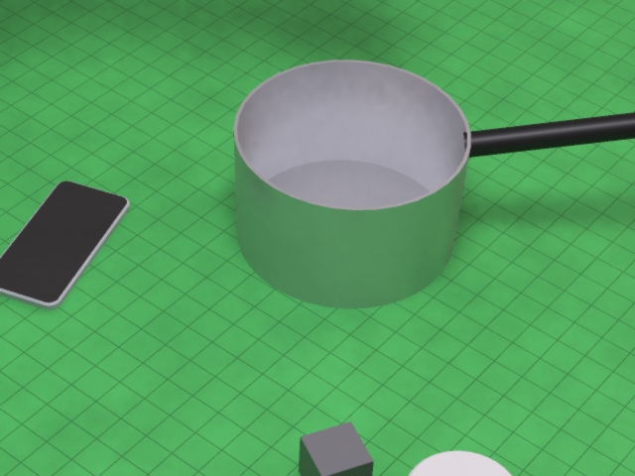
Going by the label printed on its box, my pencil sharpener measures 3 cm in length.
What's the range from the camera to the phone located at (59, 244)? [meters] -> 1.38 m
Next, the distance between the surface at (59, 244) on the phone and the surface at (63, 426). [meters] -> 0.2 m
